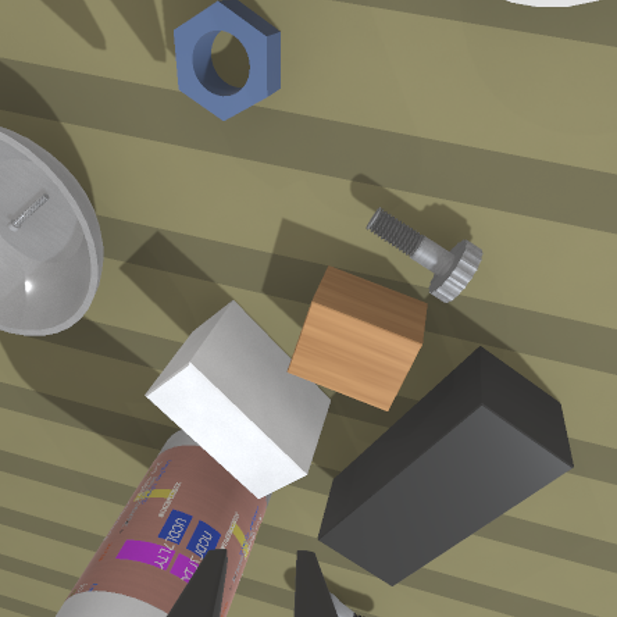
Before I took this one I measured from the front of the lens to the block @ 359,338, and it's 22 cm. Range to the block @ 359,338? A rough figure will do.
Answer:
The distance from the camera to the block @ 359,338 is 22 cm.
